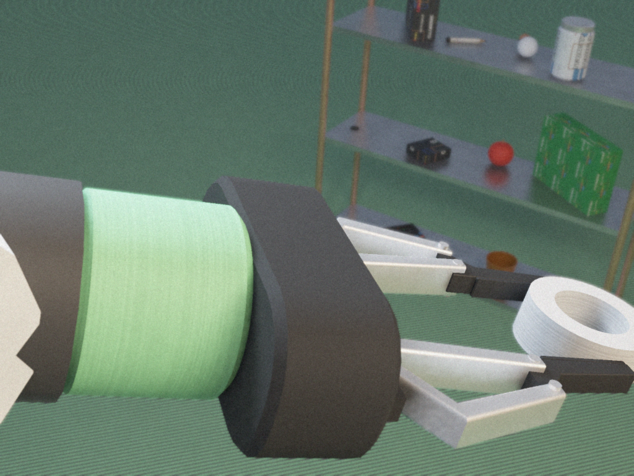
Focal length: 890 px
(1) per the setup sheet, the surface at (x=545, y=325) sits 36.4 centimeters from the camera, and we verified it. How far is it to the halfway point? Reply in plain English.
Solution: Going by the figure you gave, it's 18.2 centimeters.
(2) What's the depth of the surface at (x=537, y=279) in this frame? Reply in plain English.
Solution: The distance from the camera to the surface at (x=537, y=279) is 39.3 centimeters.
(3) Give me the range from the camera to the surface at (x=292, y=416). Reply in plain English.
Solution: Seen from the camera, the surface at (x=292, y=416) lies at a depth of 27.3 centimeters.
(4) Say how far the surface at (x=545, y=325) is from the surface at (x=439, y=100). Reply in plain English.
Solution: Straight-line distance, the surface at (x=545, y=325) to the surface at (x=439, y=100): 317.4 centimeters.
